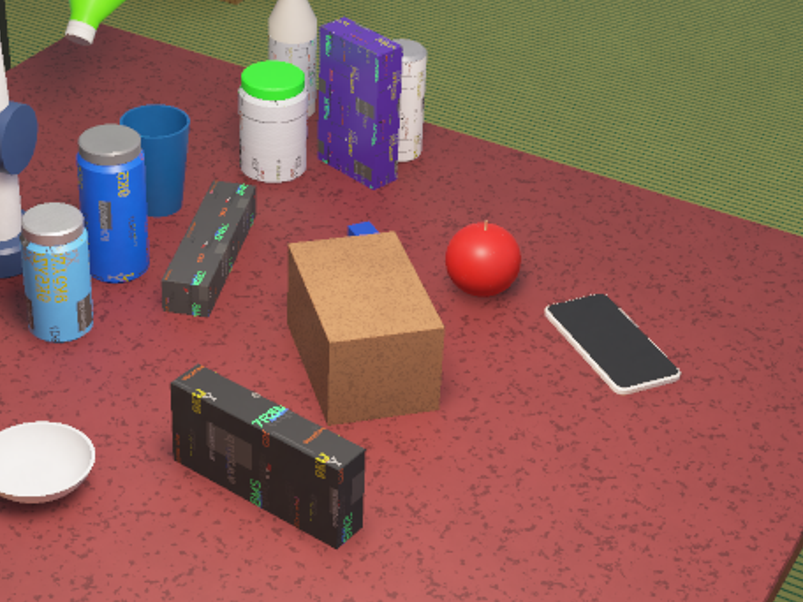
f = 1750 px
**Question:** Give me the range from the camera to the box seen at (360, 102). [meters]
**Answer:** 1.9 m from the camera.

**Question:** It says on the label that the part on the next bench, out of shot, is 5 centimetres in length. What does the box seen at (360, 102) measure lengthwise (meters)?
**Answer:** Approximately 0.17 m.

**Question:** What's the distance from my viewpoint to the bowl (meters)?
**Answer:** Estimated at 1.54 m.

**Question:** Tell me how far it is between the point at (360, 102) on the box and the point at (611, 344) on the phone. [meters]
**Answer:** Approximately 0.41 m.

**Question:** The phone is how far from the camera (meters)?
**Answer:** It's roughly 1.71 m from the lens.

